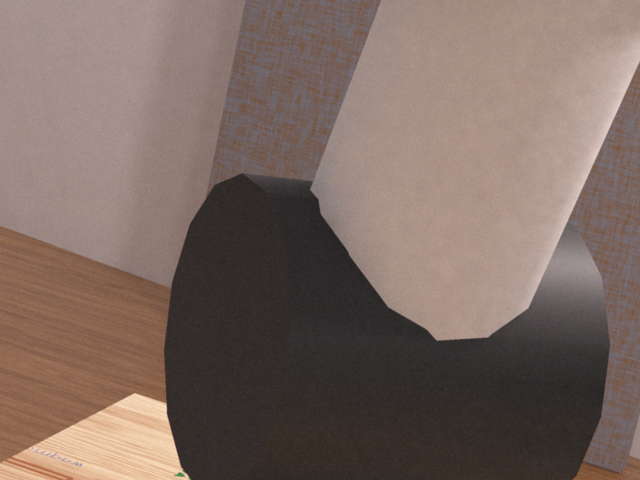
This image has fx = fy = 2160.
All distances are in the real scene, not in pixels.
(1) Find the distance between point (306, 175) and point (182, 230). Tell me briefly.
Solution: approx 51 cm
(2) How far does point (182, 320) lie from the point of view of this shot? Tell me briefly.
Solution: Around 69.3 cm.
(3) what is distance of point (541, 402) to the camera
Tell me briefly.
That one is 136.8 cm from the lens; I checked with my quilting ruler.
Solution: It's 136.8 cm.
